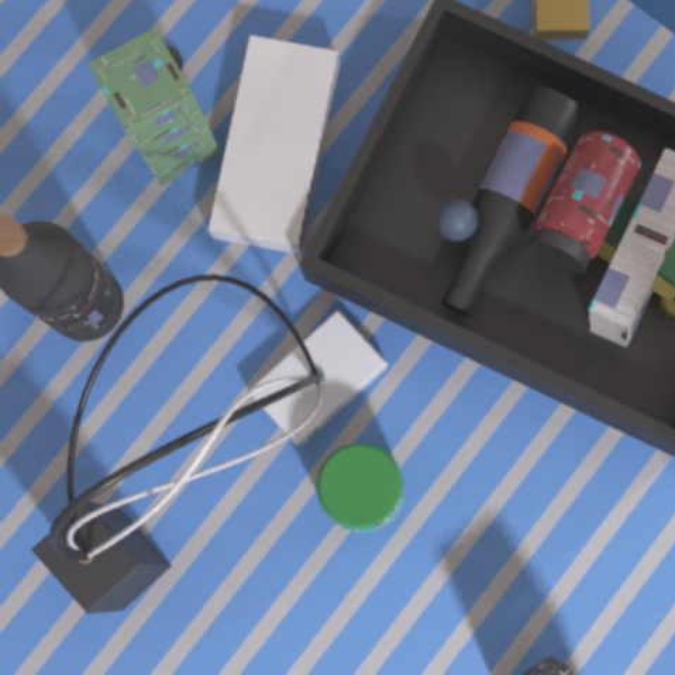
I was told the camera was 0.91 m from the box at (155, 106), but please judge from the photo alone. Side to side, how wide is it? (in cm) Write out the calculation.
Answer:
Distance ≈ 132.6 cm
Edge pixels: (122, 126), (190, 87)
Span in pixels = √((190 - 122)² + (126 - 87)²) = 78 px
Focal length ≈ 1510 px
Actual span = distance × span in pixels / focal length = 132.6 × 78 / 1510 = 6.8 cm
